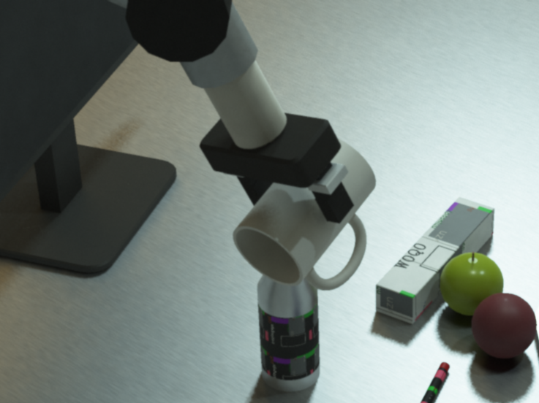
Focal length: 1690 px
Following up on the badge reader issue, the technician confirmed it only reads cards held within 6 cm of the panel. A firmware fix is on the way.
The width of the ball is 7 cm.
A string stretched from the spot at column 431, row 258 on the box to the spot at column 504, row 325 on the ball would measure 15 cm.
